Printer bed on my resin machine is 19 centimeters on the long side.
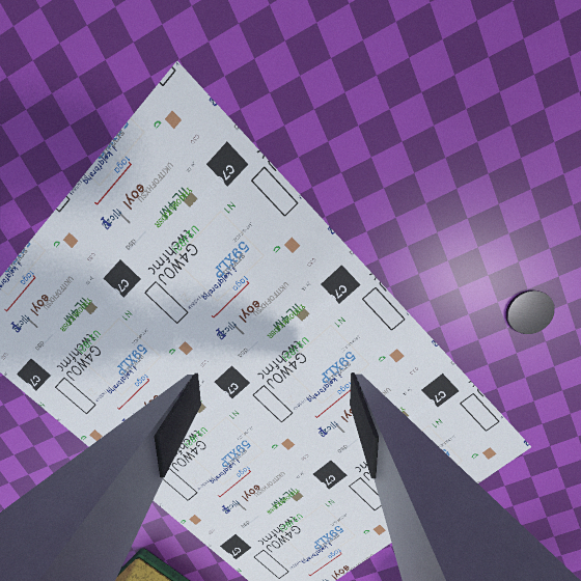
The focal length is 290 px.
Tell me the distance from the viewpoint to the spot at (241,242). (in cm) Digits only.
16.3
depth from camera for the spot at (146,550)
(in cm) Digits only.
20.9
